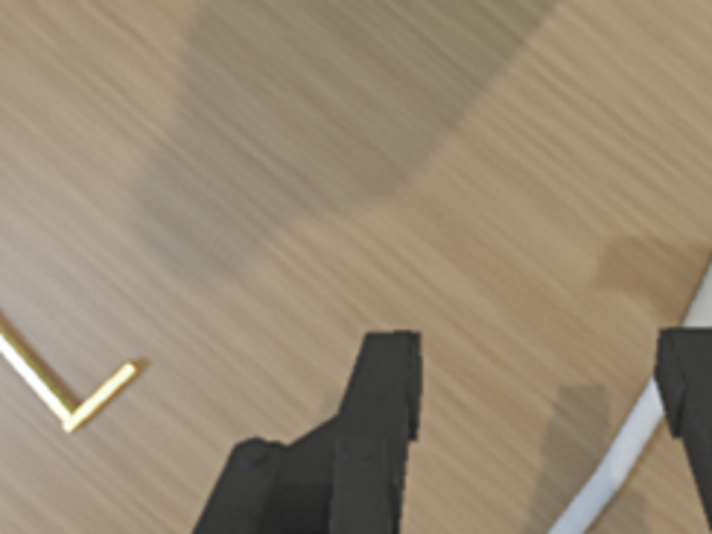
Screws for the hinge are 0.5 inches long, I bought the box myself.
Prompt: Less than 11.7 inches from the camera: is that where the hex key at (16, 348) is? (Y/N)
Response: Y.

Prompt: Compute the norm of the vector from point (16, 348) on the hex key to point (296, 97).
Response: Roughly 3.6 inches.

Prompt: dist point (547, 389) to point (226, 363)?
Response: Roughly 3 inches.

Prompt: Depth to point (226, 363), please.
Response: Roughly 8 inches.

